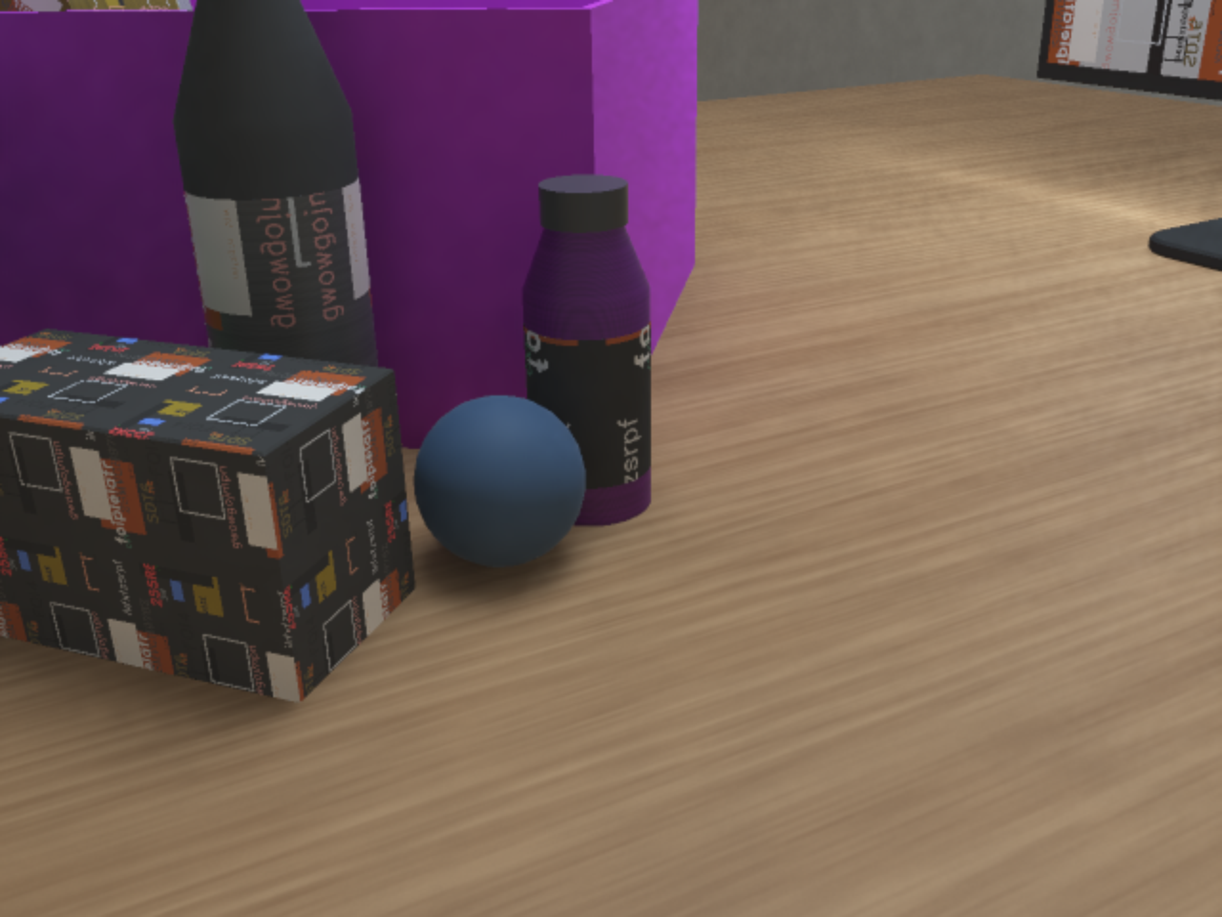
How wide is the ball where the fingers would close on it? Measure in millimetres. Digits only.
54
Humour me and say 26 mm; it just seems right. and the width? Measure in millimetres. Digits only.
54
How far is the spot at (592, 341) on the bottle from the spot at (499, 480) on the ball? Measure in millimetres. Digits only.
62
